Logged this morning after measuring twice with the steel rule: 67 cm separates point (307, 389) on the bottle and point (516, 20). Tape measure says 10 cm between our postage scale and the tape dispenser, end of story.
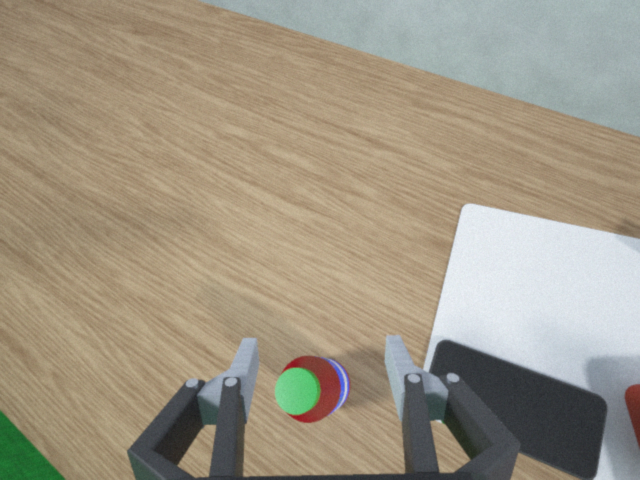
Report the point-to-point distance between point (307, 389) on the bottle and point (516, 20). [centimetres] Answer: 67 cm.
